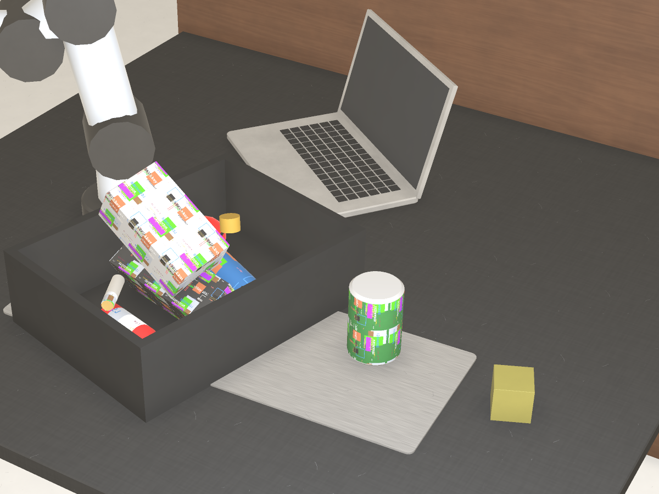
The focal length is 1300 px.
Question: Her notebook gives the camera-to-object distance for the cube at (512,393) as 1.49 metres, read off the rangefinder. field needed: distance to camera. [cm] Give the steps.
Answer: Distance from the camera: about 149.0 cm (as stated)
No estimate is needed, so the answer is 149.0 cm.
